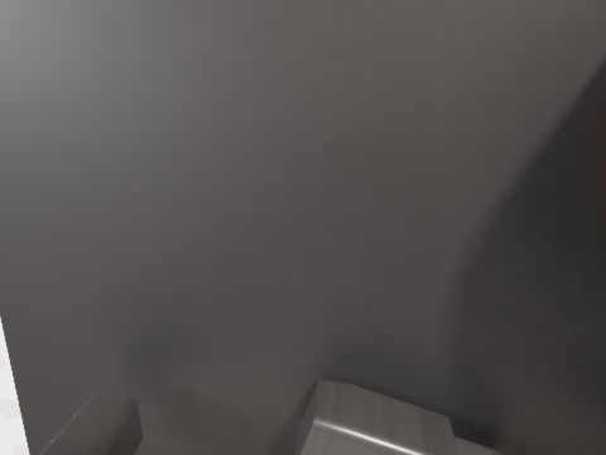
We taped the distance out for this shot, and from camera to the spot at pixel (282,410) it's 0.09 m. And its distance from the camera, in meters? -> 0.09 m
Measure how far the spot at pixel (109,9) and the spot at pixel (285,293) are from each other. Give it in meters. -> 0.05 m
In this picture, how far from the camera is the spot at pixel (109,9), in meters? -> 0.07 m
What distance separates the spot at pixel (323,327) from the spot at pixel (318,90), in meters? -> 0.04 m
